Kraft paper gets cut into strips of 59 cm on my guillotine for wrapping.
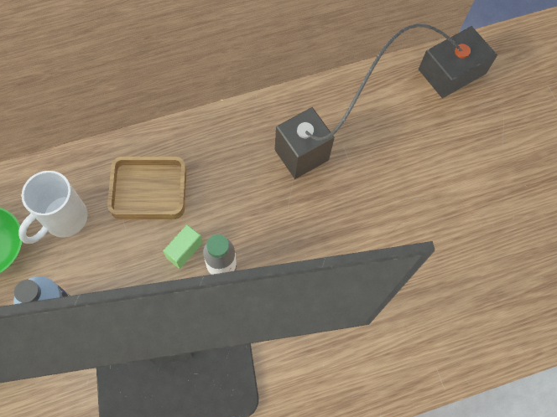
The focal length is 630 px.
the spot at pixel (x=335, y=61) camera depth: 161 cm
